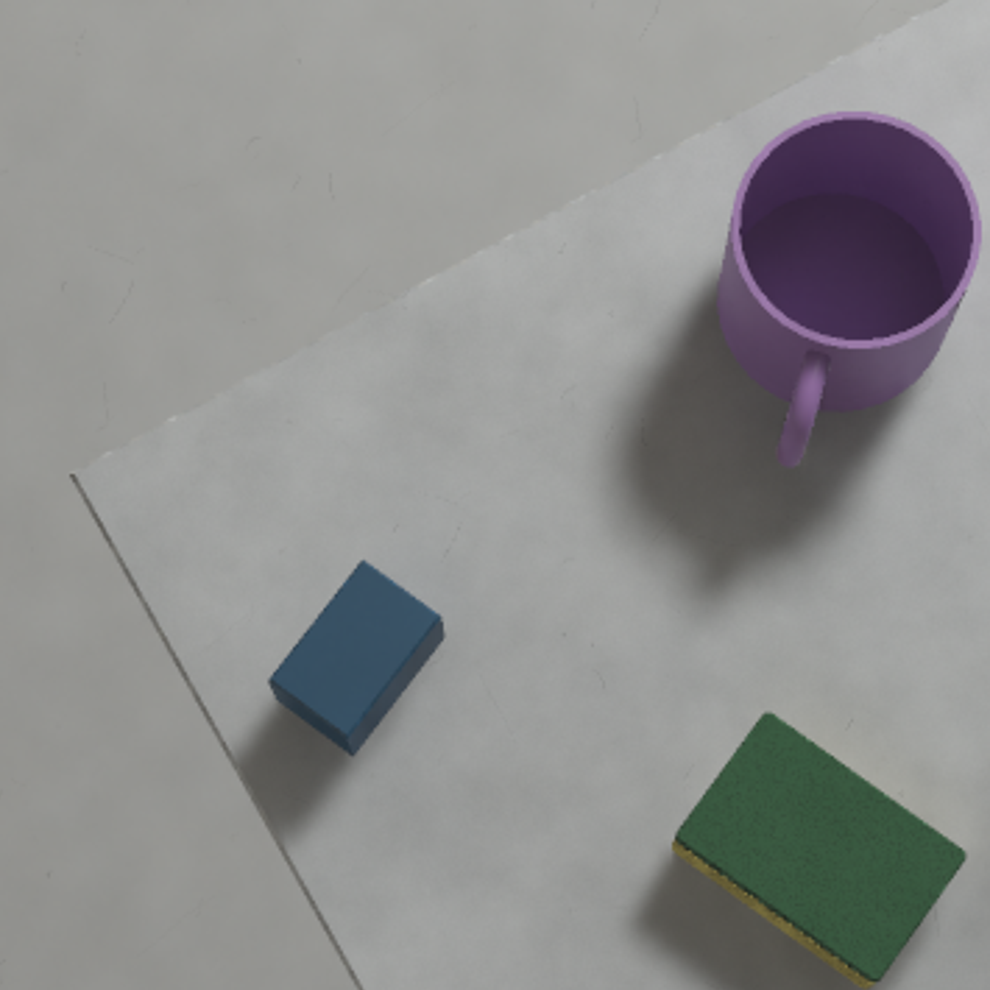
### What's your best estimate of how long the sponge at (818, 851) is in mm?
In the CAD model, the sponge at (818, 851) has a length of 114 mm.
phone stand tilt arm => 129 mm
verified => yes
114

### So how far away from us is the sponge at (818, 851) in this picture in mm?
1311

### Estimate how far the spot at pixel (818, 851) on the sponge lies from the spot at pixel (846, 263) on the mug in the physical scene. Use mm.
302

